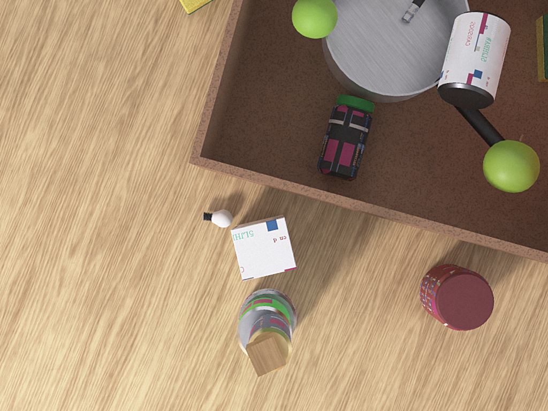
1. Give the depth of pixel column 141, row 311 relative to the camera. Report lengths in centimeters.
about 134.8 cm
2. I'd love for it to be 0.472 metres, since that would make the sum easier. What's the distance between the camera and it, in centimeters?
about 134.8 cm
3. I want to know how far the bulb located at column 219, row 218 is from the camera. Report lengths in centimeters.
about 132.1 cm
